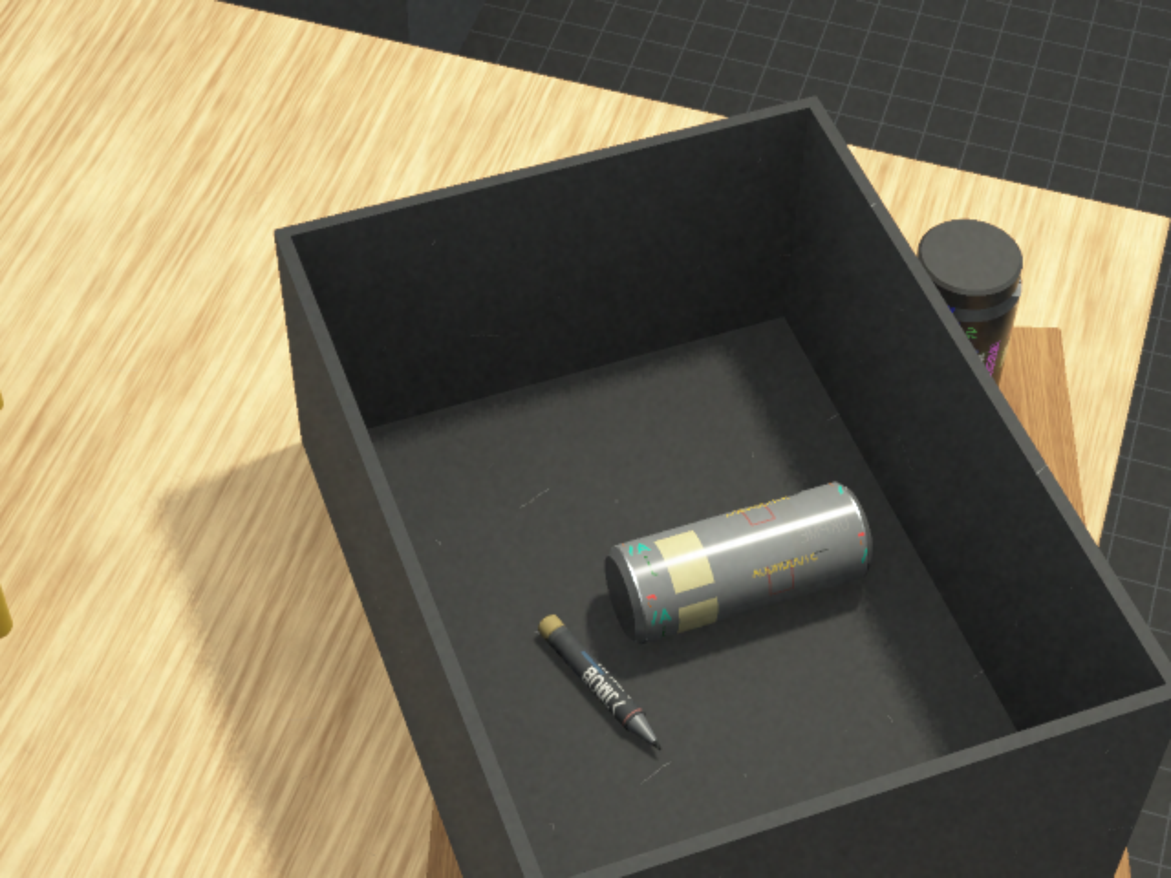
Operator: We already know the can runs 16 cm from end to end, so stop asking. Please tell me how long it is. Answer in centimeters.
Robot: 16
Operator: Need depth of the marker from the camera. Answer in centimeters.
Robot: 134
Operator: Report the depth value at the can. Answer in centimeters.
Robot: 135
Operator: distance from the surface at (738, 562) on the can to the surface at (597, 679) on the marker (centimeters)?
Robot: 11
